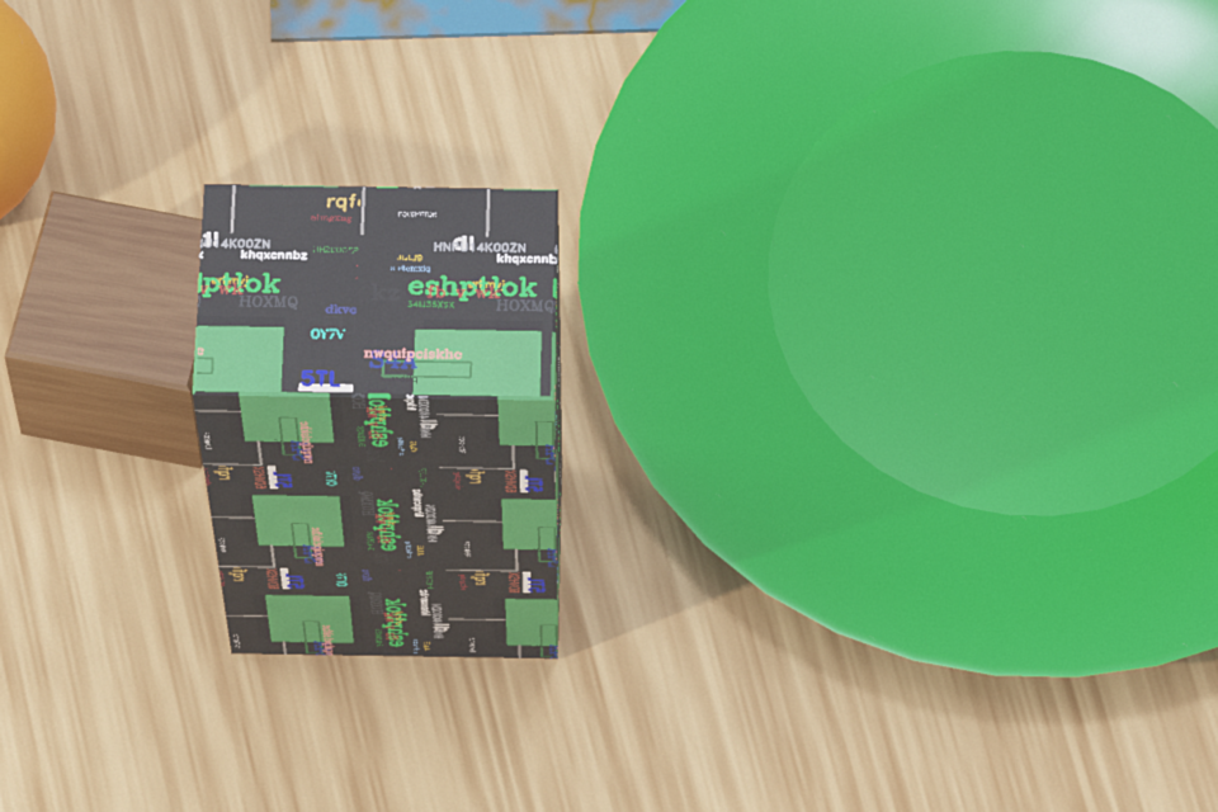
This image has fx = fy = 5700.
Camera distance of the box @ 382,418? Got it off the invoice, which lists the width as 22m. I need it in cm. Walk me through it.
22m can't be right, so I'll go by the picture.
True span: about 9.5 cm
Edges: (196, 418), (560, 424)
Span in the image = sqrt((560 - 196)^2 + (424 - 418)^2) = 364 px
Distance = focal length * true span / span in the image = 5700 * 9.5 / 364 = 148.8 cm
